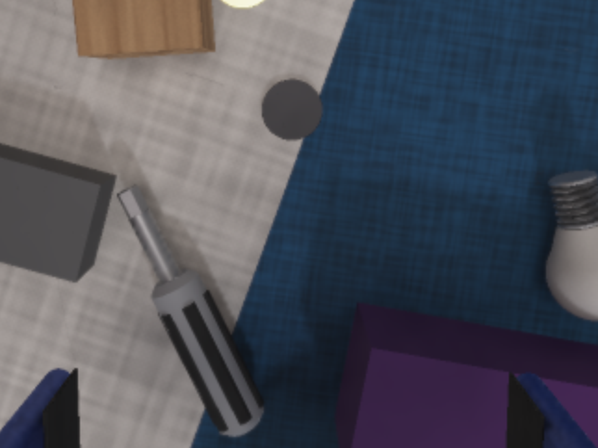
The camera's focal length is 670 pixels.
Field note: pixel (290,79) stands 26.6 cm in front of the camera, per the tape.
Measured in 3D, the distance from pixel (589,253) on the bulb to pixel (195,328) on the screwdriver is 15.2 cm.
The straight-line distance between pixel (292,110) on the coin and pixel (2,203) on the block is 11.7 cm.
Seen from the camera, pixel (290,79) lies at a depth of 26.6 cm.
